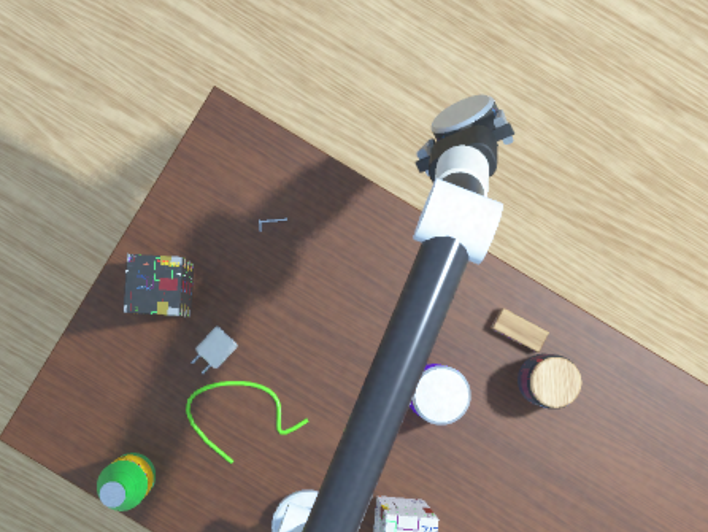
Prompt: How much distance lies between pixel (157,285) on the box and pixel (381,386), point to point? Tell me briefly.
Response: 0.35 meters or so.

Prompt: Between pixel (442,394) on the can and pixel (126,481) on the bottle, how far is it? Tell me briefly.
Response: About 0.4 meters.

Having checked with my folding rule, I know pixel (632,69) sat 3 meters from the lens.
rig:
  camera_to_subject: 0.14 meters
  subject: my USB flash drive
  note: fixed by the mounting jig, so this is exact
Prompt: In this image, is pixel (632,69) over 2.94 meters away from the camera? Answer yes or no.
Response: yes

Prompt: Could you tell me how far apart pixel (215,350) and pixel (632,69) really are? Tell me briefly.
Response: 1.23 meters

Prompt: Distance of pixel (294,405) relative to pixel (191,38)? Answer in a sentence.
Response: I get 1.05 meters.

